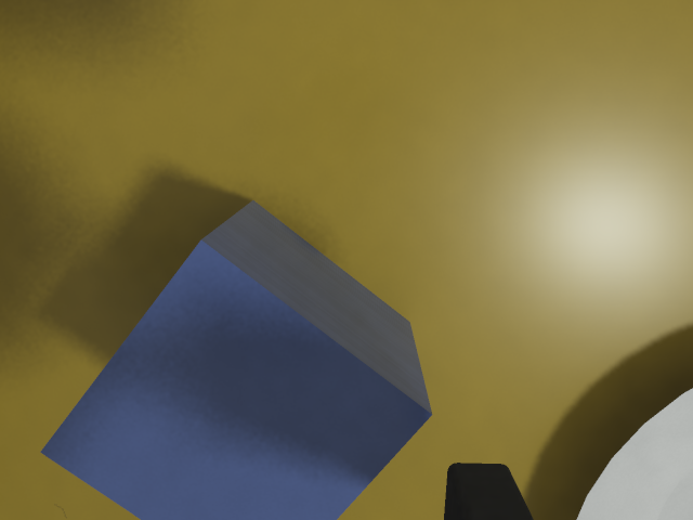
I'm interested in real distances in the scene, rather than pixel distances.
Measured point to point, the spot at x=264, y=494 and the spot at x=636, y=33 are 15 cm apart.
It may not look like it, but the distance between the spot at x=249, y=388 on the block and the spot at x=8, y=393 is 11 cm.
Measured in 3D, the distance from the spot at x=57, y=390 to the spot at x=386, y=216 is 12 cm.
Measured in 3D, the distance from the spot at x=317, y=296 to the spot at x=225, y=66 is 7 cm.
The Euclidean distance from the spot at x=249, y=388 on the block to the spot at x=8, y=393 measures 11 cm.
